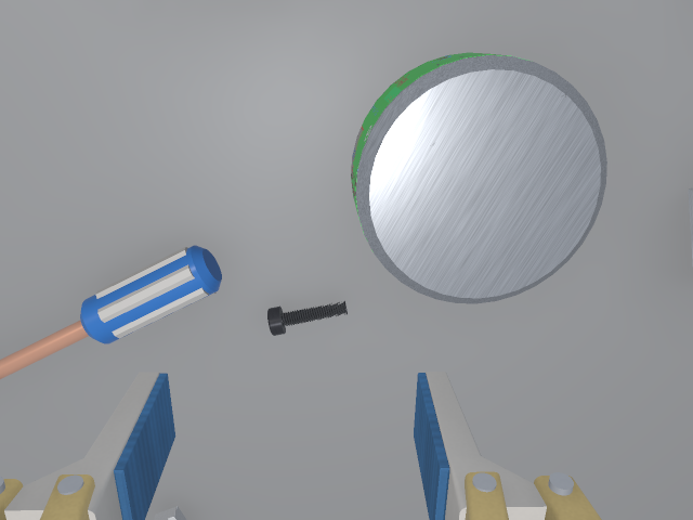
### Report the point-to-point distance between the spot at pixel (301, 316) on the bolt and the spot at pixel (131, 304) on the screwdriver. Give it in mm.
roughly 65 millimeters

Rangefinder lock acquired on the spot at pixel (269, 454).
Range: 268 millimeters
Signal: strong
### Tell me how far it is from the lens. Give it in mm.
268 millimeters

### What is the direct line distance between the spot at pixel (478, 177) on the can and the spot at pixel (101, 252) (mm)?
roughly 146 millimeters

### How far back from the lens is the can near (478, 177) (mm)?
roughly 191 millimeters

